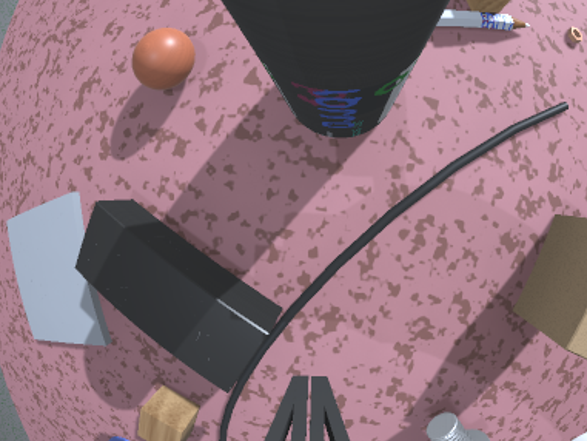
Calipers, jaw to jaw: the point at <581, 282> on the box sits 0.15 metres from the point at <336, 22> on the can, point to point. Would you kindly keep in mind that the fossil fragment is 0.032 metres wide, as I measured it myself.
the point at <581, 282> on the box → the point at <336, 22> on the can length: 0.15 metres
